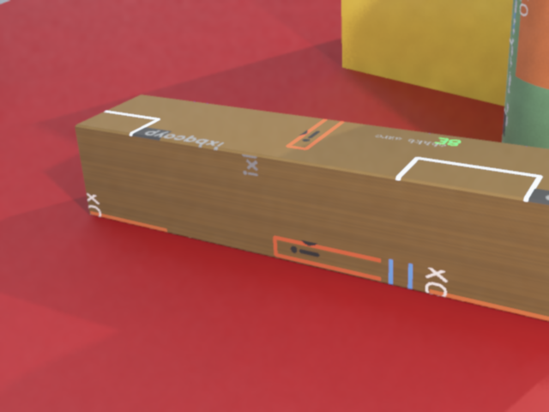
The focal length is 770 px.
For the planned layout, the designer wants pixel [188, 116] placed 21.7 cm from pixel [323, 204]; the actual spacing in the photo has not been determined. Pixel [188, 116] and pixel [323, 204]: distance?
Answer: about 7.6 cm
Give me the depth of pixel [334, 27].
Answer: about 59.6 cm
